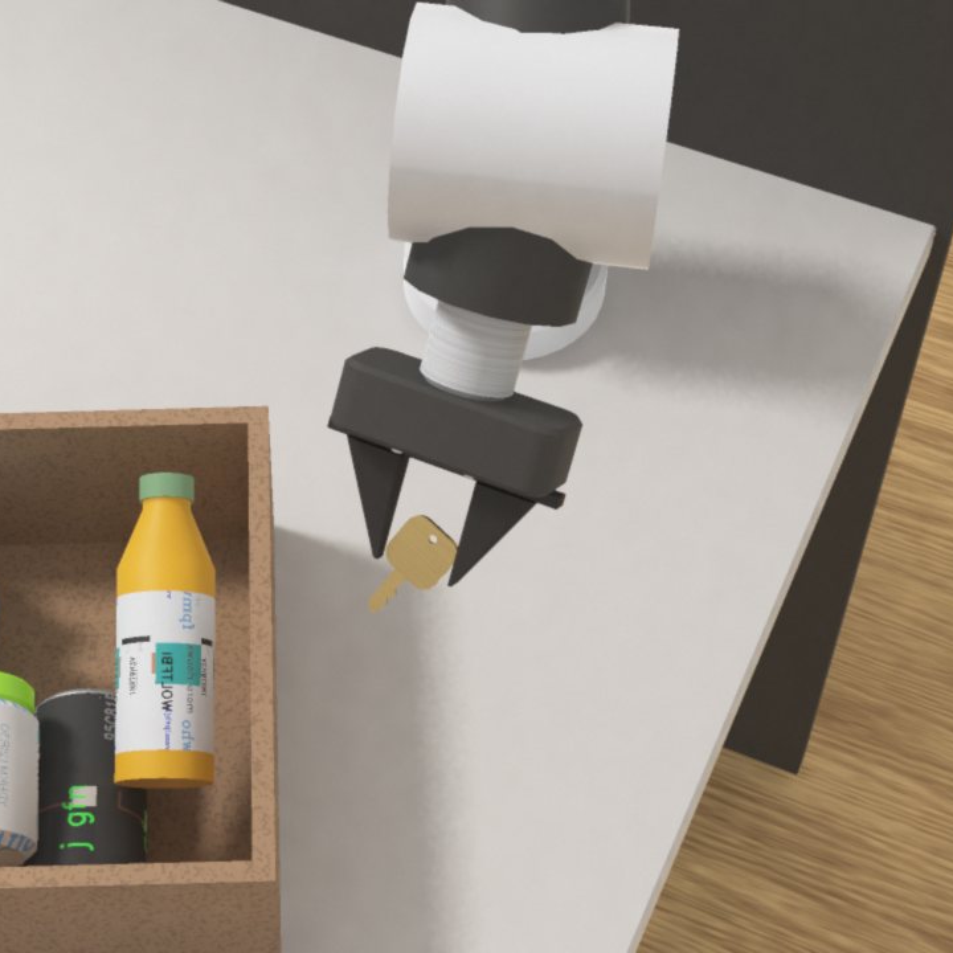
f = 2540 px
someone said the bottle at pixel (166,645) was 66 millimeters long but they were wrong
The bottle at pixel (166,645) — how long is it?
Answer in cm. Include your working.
Distance from the camera ≈ 136.2 cm
Opposite edges: (164, 473), (164, 788)
Size in pixels = 788 - 473 = 315 px
Actual size = distance from the camera · size in pixels / focal length = 136.2 · 315 / 2540 = 16.9 cm
